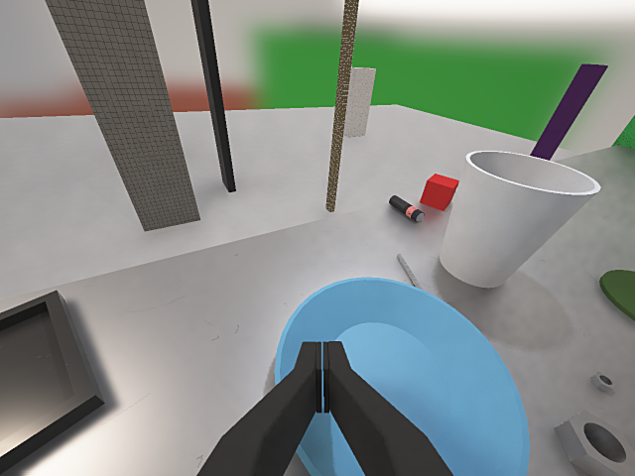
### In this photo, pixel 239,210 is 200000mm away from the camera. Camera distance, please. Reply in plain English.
Roughly 1619mm. The 200000mm figure must have the wrong number or unit.

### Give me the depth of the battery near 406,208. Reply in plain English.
Close to 326mm.

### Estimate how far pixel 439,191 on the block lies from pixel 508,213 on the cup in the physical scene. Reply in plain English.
roughly 165mm

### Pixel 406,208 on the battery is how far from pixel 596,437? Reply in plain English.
I'd say 241mm.

